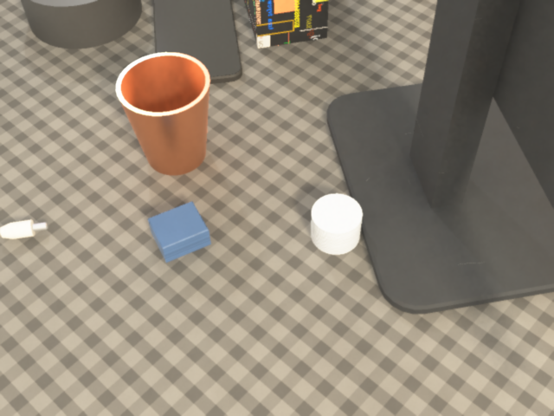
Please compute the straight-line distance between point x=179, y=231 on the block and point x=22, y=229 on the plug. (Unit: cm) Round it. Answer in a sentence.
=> In the real scene, point x=179, y=231 on the block and point x=22, y=229 on the plug are separated by 12 cm, point to point.
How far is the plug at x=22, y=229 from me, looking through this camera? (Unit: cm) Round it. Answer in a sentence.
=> The z-distance from the camera to the plug at x=22, y=229 is 54 cm.
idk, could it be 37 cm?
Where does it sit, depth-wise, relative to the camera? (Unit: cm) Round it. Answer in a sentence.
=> The depth of the plug at x=22, y=229 is 54 cm.
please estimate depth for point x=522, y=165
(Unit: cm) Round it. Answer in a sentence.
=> Seen from the camera, point x=522, y=165 lies at a depth of 57 cm.
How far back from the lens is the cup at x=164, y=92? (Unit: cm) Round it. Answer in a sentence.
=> In camera coordinates, the cup at x=164, y=92 has a depth of 58 cm.
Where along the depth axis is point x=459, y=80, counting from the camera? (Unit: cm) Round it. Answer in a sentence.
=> Seen from the camera, point x=459, y=80 lies at a depth of 44 cm.
